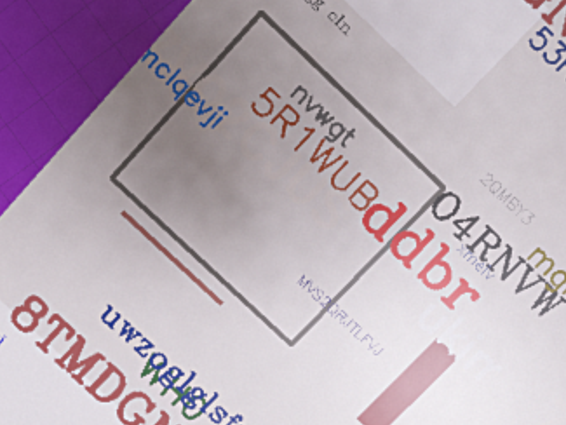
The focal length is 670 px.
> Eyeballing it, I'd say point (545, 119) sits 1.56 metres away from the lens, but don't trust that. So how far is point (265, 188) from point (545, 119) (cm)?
roughly 8.1 cm
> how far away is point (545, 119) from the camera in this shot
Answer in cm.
roughly 18.8 cm
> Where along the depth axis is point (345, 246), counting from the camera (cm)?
roughly 19.2 cm
